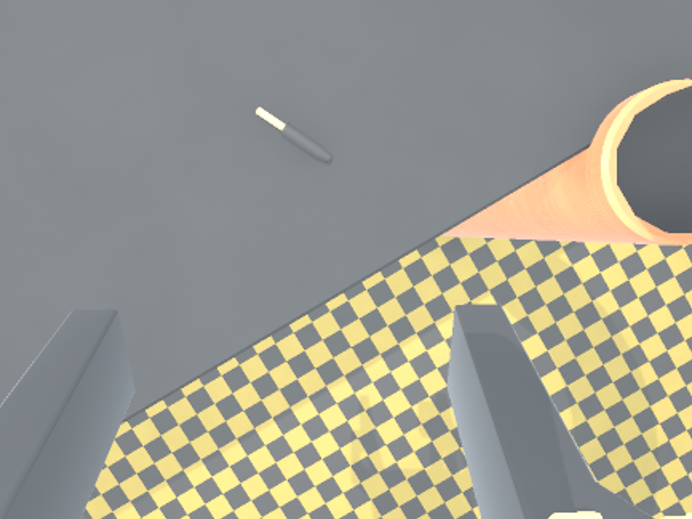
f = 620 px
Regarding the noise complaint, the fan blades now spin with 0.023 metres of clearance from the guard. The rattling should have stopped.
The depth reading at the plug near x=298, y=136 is 0.348 metres.
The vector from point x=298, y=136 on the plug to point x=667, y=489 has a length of 0.968 metres.
